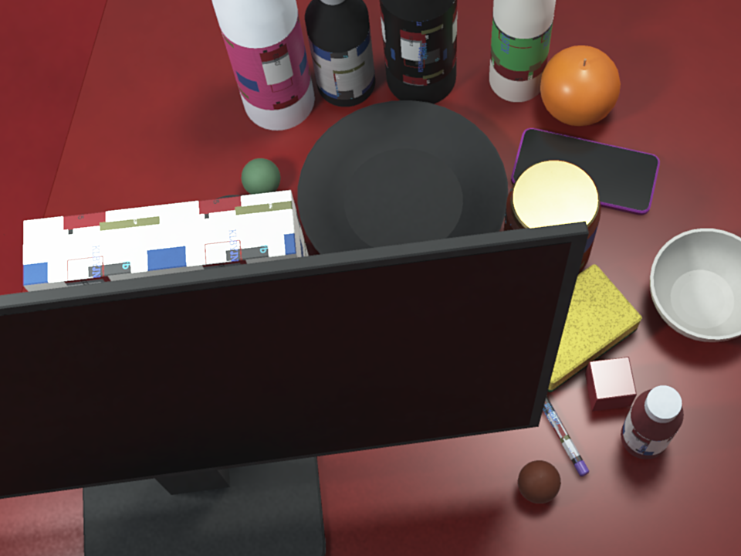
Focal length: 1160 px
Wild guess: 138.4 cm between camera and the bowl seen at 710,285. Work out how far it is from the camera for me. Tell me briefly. The depth is 115.5 cm.
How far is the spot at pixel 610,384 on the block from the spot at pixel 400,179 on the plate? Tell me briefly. Around 31.1 cm, point to point.
